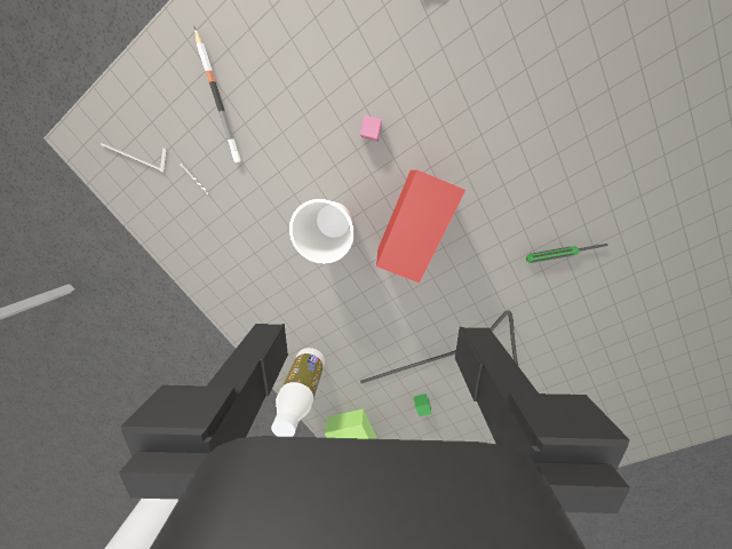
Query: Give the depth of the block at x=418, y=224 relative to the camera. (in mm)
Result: 294mm
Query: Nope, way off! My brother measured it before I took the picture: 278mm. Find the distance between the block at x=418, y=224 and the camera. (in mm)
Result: 278mm
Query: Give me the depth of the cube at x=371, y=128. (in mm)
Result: 298mm
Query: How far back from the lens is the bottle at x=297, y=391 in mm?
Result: 349mm
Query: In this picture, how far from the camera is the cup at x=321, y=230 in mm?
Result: 359mm
